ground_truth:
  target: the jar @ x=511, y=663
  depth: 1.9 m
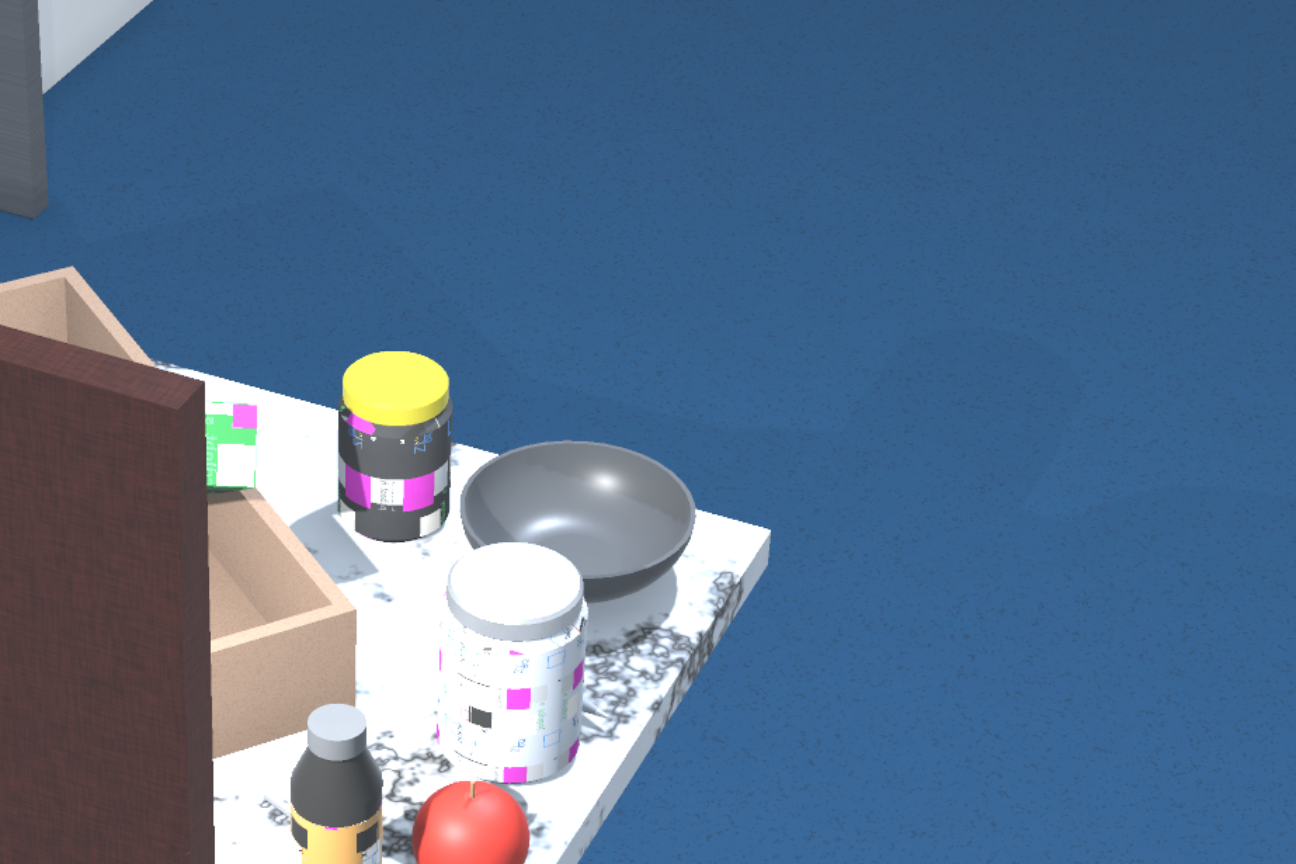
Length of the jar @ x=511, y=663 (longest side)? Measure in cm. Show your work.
Depth ≈ 190.0 cm, as given
Opposite edges: (509, 783), (515, 543)
Size in the image = sqrt((515 - 509)^2 + (783 - 543)^2) = 240 px
Focal length ≈ 3410 px
Real size = depth * size in the image / focal length = 190.0 * 240 / 3410 = 13.4 cm
